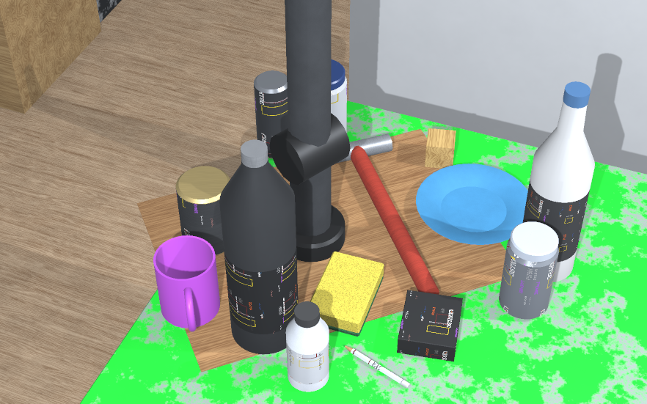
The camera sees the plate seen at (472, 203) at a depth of 1.6 metres.
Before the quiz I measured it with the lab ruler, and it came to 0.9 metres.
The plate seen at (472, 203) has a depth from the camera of 0.9 metres.
